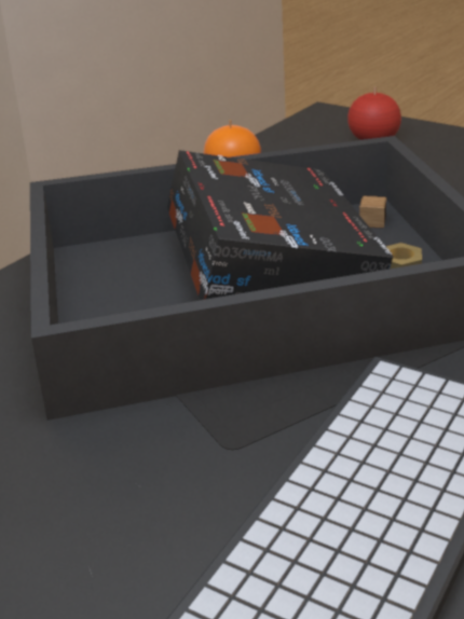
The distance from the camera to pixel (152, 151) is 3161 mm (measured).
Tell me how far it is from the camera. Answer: 3161 mm.
